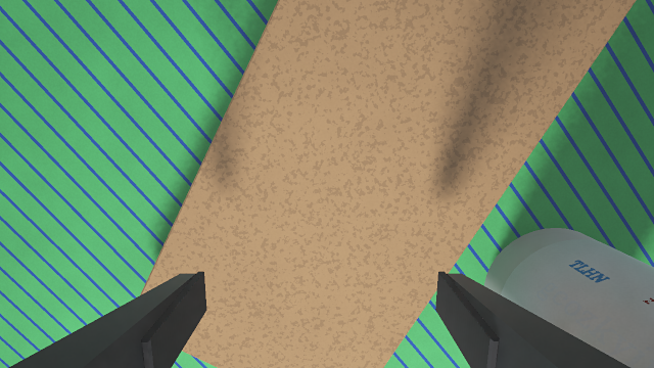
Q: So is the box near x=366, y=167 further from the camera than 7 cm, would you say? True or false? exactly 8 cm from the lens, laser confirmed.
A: true
